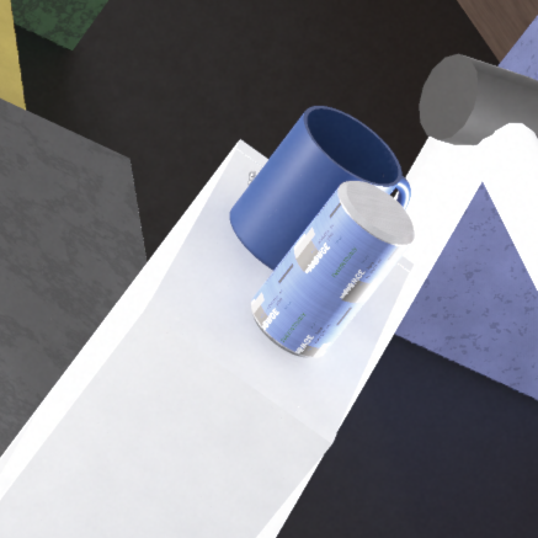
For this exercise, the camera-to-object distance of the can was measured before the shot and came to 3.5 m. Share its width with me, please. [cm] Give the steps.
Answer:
Depth: about 350.0 cm (from the question)
Edge pixels: (297, 242), (368, 297)
Size in pixels = sqrt((368 - 297)^2 + (297 - 242)^2) = 90 px
Focal length: about 4800 px
True size = depth * size in pixels / focal length = 350.0 * 90 / 4800 = 6.6 cm
